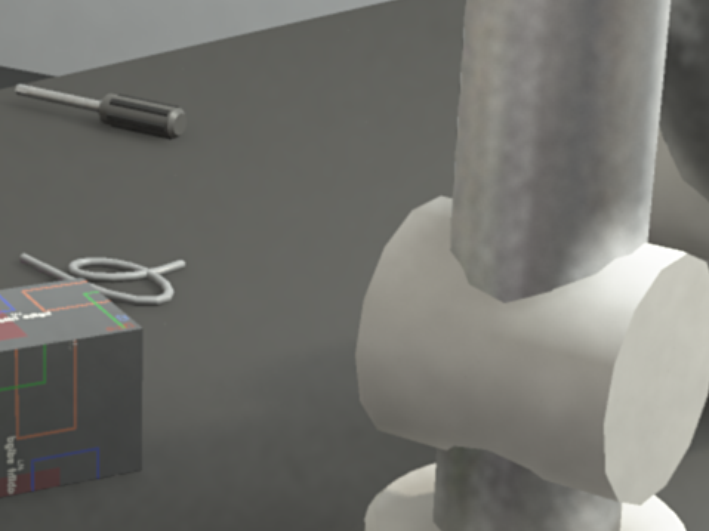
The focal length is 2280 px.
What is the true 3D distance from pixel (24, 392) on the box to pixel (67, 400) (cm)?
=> 2.2 cm
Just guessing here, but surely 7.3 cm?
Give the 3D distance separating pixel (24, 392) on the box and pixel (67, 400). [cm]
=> 2.2 cm
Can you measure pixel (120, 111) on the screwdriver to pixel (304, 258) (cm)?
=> 27 cm
